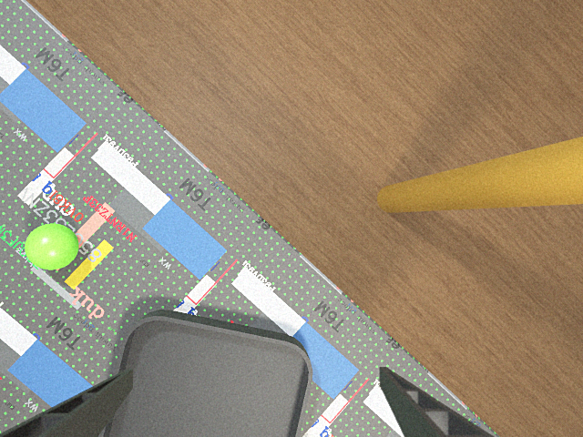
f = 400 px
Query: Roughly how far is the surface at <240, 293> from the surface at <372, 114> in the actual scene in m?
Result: 1.023
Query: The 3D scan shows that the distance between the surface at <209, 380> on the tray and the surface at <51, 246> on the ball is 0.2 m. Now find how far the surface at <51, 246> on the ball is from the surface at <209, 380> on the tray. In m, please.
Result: 0.2
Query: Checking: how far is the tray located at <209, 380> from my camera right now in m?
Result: 0.407
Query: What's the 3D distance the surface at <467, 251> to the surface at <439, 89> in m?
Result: 0.557
